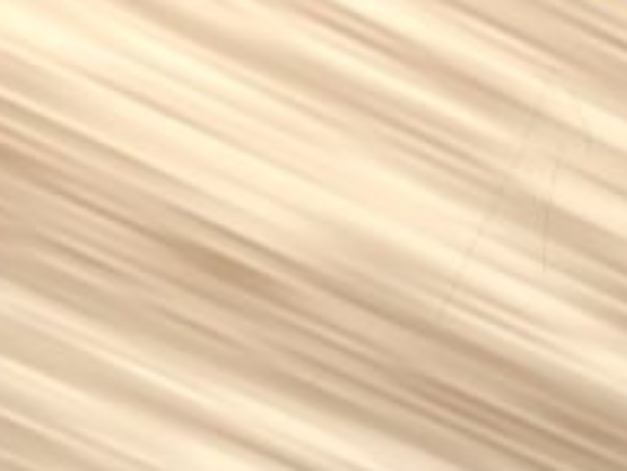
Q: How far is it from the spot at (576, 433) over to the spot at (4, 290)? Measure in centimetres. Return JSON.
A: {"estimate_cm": 12}
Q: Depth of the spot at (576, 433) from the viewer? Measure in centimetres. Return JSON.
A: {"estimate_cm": 26.5}
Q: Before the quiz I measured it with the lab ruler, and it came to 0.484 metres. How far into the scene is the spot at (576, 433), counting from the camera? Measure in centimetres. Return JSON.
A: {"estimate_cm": 48.4}
